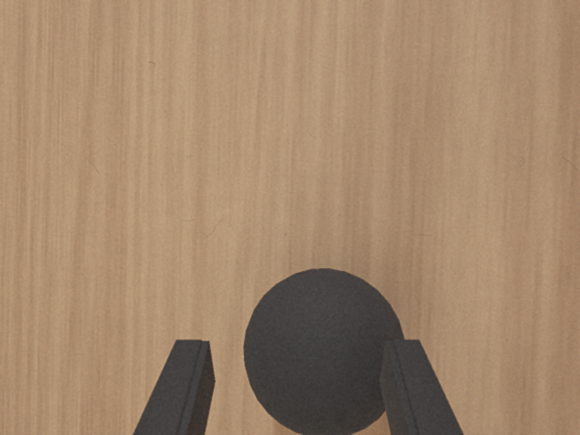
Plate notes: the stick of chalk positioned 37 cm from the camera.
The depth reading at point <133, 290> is 15 cm.
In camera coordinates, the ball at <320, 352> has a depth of 9 cm.
